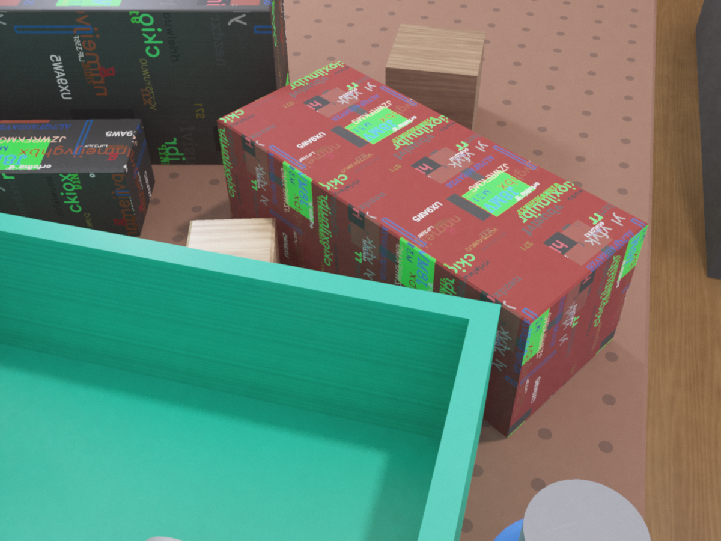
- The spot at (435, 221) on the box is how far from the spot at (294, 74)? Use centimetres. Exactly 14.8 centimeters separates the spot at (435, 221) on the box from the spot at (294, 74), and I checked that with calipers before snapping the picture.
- 14.8 centimeters
